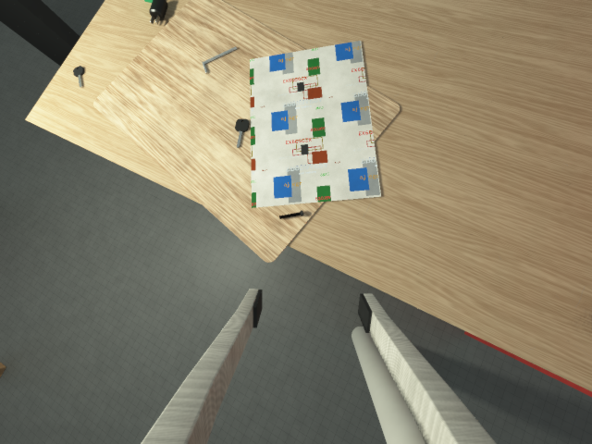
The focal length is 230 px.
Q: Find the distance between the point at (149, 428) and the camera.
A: 112 centimetres
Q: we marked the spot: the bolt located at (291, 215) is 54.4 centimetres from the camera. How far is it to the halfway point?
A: 27.2 centimetres
